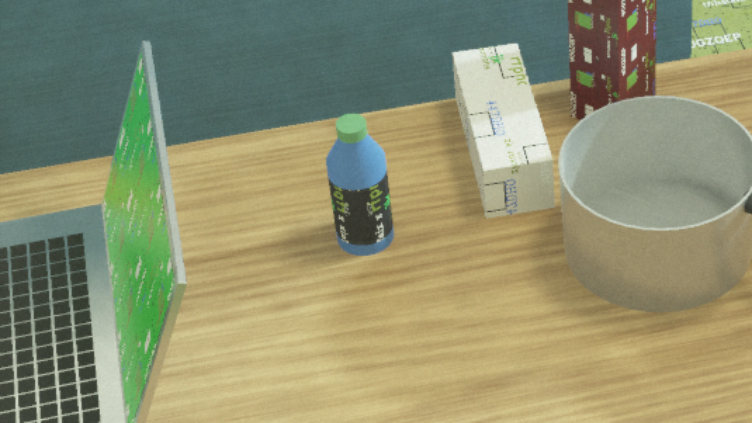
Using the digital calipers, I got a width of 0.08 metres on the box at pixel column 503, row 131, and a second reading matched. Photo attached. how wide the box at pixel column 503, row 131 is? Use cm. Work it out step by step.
Physical size = 8.0 cm (your figure)
There's nothing to calculate: the width is 8.0 cm.
